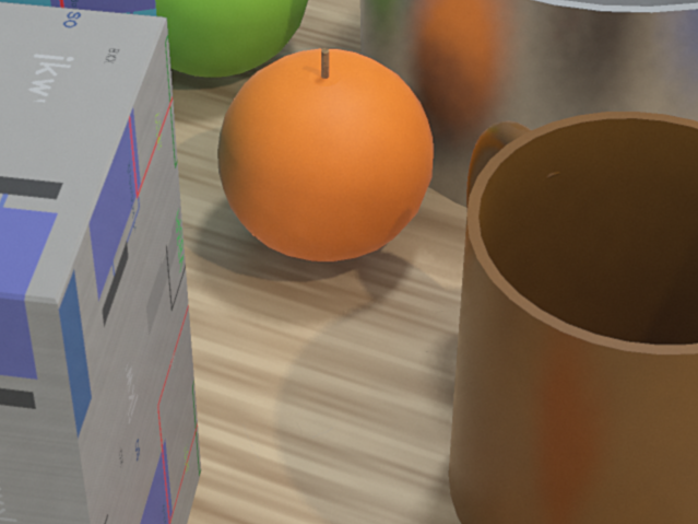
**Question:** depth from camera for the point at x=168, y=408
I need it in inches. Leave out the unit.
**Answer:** 18.3

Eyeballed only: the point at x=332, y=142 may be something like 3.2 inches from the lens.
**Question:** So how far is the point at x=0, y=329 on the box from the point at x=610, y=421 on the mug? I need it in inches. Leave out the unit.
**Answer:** 6.4

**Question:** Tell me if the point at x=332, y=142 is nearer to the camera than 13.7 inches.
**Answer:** No

